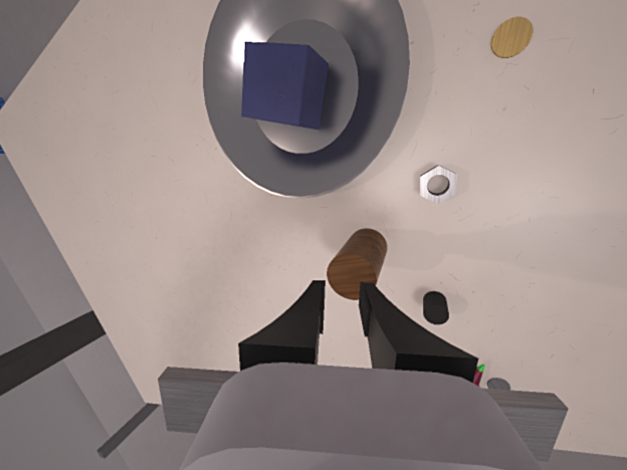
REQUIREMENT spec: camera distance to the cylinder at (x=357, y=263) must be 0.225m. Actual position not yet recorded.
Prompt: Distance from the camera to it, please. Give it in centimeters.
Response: 18.3 cm.

